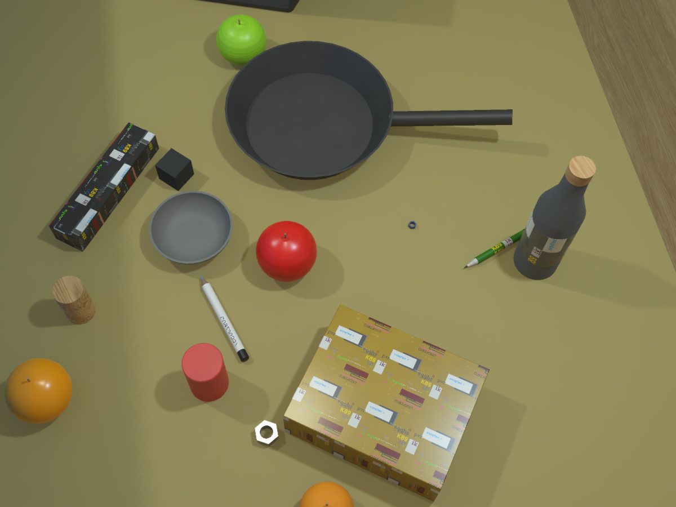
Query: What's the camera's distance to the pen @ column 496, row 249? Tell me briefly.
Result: Roughly 116cm from the viewpoint.
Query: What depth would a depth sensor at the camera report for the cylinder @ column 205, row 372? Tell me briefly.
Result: Close to 100cm.
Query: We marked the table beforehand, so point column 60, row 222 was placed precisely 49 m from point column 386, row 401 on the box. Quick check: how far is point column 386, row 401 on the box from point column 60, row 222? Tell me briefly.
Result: 49 m can't be right. It looks like about 49cm.
